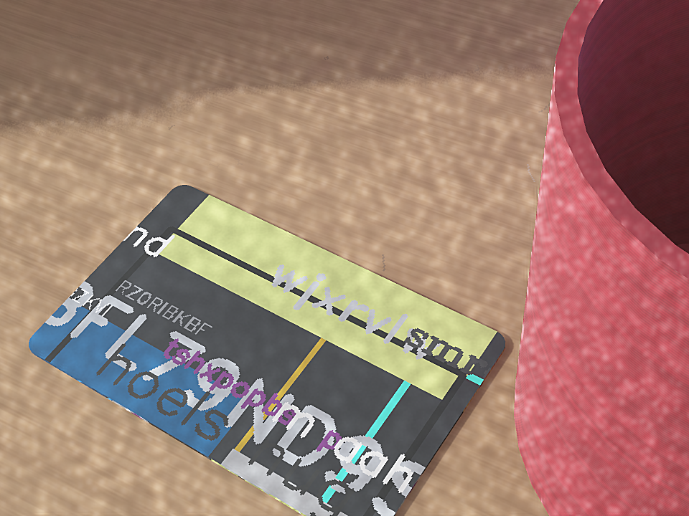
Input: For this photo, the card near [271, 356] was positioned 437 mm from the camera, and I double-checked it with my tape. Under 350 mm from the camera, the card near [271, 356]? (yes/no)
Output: no
